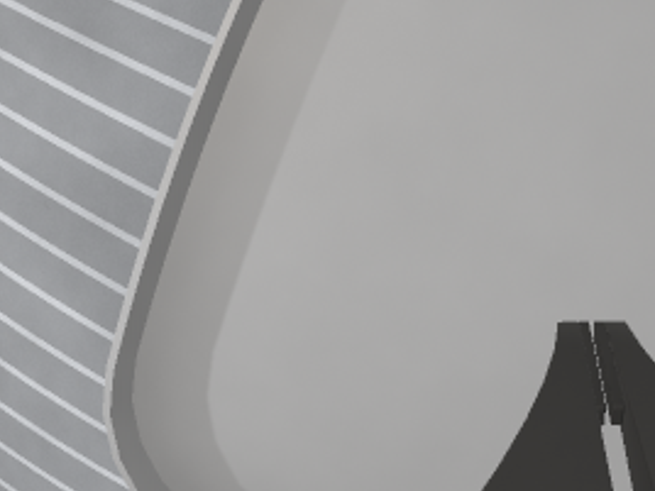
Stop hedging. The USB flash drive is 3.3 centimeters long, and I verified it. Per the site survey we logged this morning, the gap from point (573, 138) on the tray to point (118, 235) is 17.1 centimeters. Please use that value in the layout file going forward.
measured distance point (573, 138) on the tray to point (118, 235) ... 17.1 centimeters
